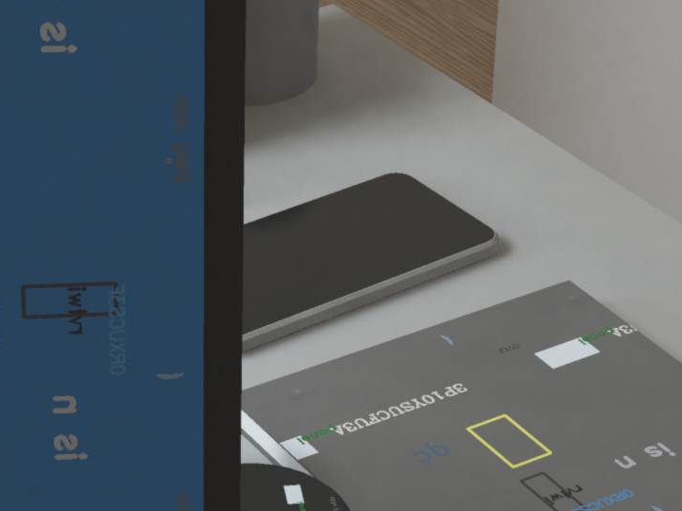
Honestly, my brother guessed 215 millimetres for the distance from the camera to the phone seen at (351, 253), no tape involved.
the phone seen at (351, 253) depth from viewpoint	1117 millimetres
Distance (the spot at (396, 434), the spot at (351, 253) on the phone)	139 millimetres
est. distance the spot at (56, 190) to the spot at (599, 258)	578 millimetres
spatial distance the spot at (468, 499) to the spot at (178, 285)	380 millimetres
